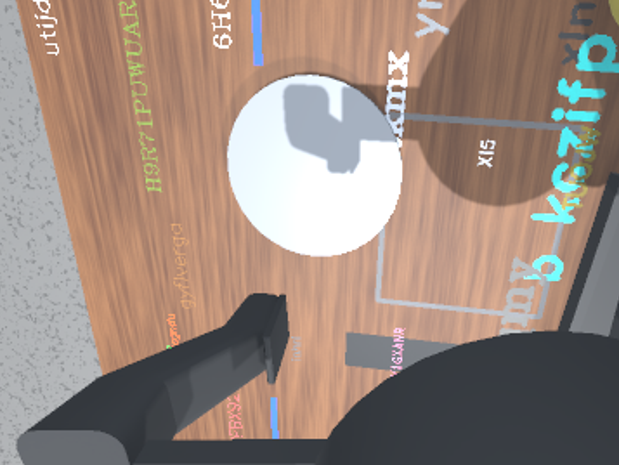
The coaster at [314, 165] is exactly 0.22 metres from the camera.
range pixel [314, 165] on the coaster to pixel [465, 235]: 0.082 metres
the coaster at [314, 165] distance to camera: 0.22 metres
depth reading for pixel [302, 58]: 0.212 metres
